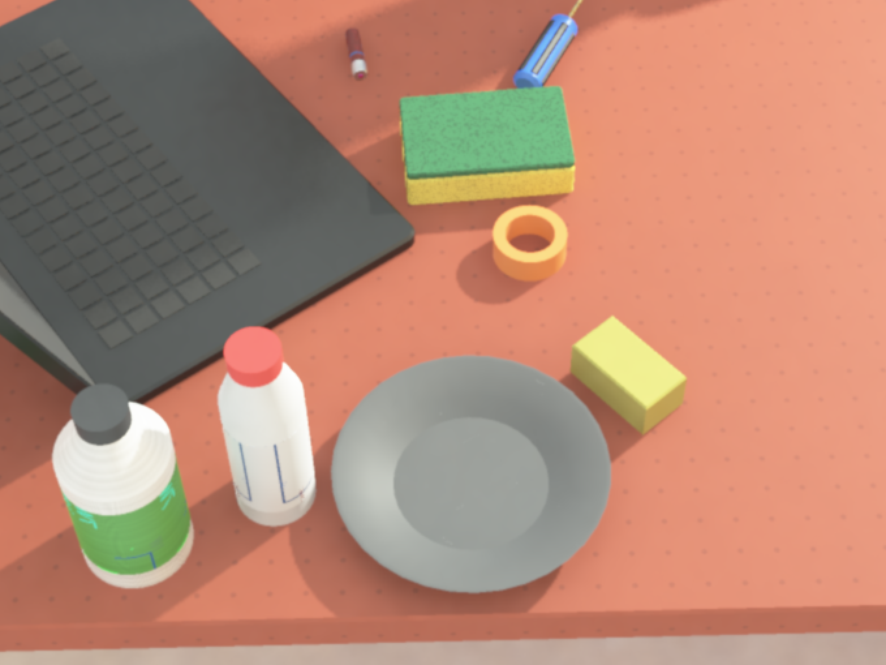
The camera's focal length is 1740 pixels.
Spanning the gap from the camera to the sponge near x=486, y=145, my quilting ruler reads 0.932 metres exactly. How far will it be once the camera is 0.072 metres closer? 0.86 metres
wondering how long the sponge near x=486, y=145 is approximately 0.089 metres
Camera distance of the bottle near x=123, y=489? approximately 0.741 metres
